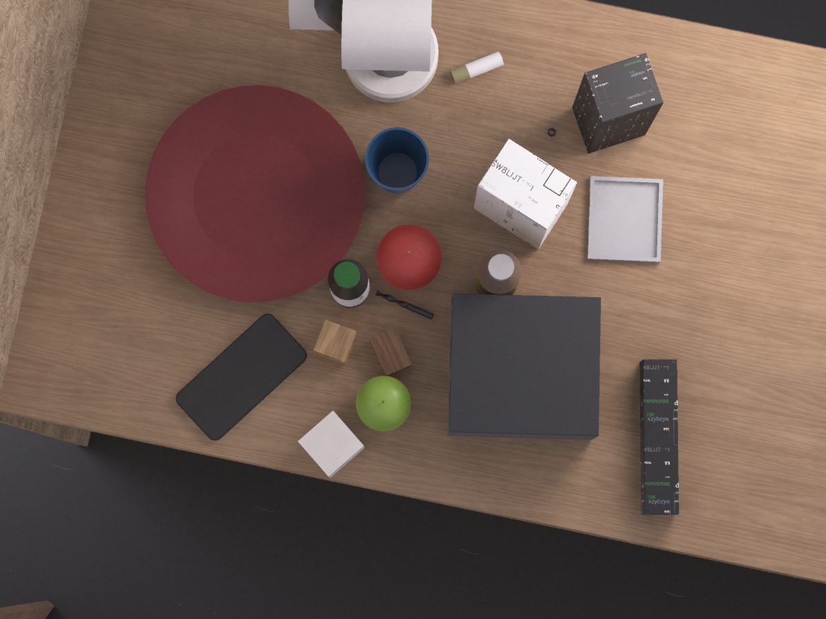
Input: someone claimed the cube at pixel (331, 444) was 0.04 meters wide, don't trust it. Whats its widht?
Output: 0.05 meters
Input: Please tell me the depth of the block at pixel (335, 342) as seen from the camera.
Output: 2.6 meters
